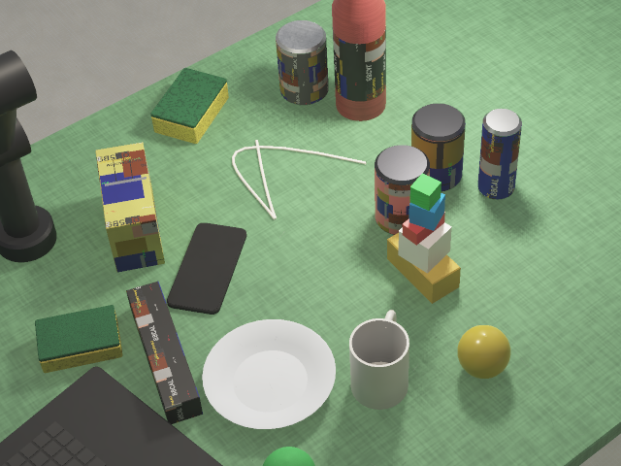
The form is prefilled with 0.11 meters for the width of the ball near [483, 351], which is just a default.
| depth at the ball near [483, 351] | 1.55 meters |
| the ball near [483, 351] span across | 0.06 meters |
